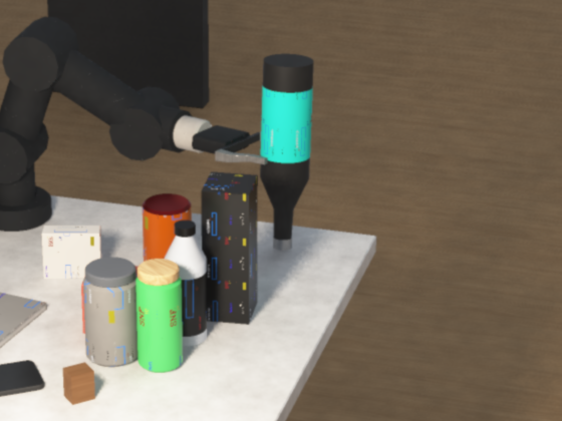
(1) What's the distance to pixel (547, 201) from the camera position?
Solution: It's 4.83 metres away.
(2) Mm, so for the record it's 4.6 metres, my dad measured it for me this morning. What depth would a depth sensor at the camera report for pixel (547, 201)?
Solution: It's 4.6 metres.
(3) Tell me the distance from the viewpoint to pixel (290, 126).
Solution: That's 2.84 metres.
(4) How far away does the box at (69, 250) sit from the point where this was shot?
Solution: Depth: 2.84 metres.
